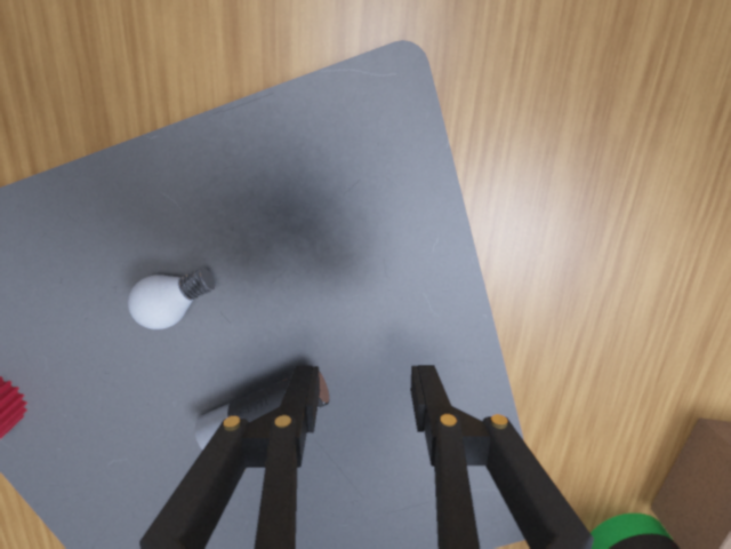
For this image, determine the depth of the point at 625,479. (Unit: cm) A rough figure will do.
28 centimeters.
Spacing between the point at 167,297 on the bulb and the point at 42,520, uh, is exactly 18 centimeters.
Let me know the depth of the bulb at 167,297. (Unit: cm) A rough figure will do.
18 centimeters.
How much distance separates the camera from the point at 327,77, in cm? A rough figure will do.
17 centimeters.
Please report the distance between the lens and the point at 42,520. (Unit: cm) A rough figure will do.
25 centimeters.
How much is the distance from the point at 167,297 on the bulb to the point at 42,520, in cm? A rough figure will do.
18 centimeters.
